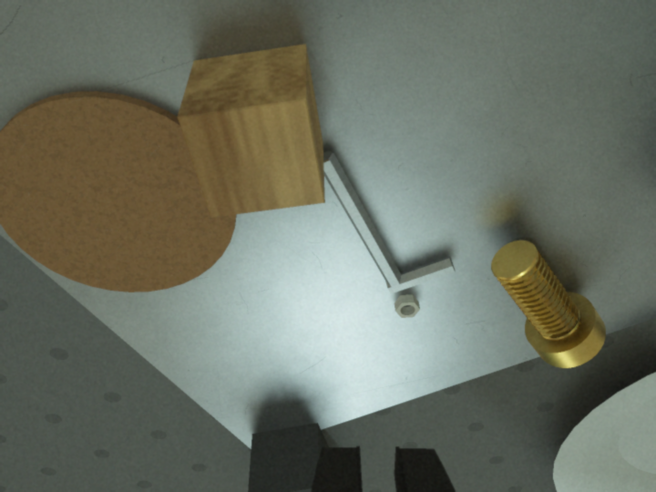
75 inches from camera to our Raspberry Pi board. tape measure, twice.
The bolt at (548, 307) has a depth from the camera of 10.3 inches.
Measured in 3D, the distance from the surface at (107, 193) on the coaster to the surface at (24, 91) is 1.8 inches.
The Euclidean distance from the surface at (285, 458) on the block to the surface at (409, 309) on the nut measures 4.4 inches.
